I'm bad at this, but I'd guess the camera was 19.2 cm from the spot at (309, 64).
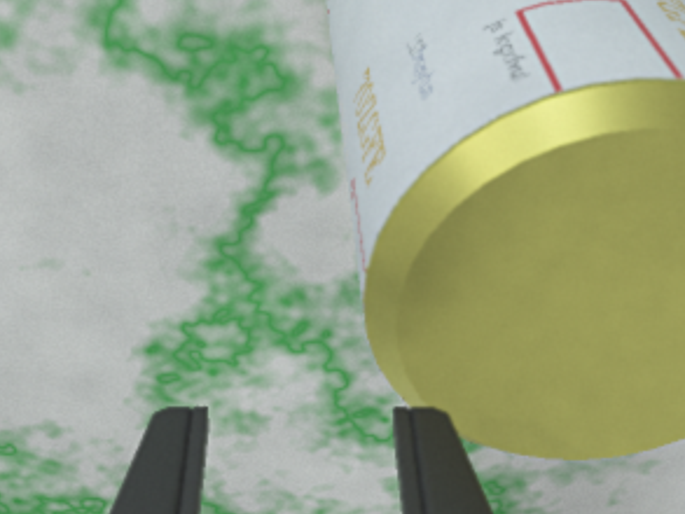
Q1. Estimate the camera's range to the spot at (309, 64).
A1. ~24.3 cm.

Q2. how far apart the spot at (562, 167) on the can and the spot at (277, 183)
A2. ~15.2 cm.

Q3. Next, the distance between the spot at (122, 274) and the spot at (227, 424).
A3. ~6.9 cm.

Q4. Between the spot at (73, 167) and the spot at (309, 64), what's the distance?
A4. ~6.9 cm.

